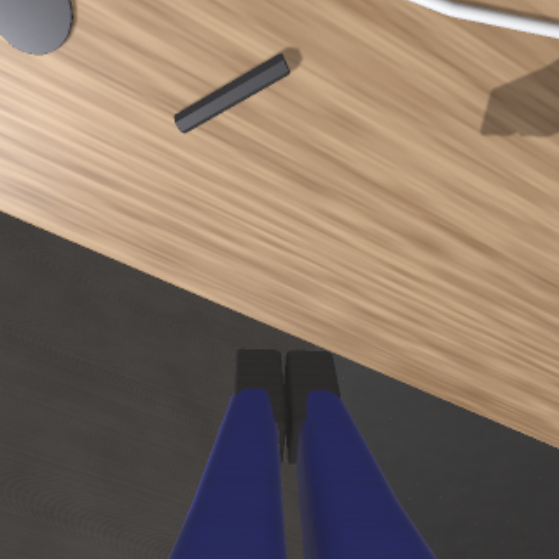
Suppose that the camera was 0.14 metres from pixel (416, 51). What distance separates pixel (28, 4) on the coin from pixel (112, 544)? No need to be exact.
0.34 metres.
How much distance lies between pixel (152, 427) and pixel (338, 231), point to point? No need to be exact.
0.35 metres.
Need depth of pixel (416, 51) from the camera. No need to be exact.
0.14 metres.
